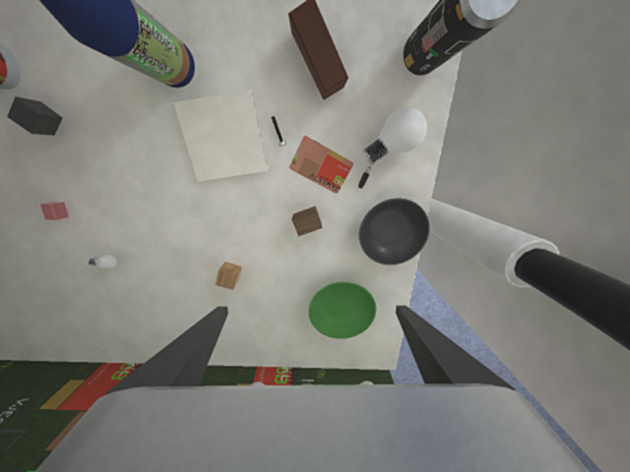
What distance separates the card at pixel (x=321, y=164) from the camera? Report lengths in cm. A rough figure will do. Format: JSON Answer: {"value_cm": 36}
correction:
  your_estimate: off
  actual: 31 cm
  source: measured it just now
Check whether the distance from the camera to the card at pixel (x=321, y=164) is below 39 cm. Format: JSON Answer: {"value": true}
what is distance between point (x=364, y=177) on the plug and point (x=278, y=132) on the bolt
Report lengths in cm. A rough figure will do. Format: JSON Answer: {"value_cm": 12}
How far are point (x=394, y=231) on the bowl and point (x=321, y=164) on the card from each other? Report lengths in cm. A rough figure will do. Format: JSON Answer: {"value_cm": 14}
